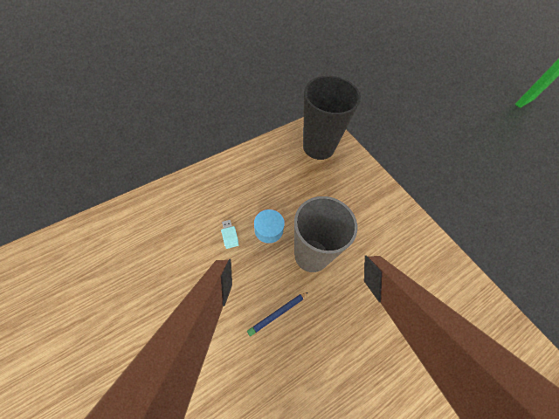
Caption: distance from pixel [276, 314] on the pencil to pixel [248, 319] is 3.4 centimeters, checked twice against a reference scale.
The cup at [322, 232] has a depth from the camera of 36.4 centimeters.
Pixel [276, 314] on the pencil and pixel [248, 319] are 3.4 centimeters apart.
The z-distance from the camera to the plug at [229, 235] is 38 centimeters.
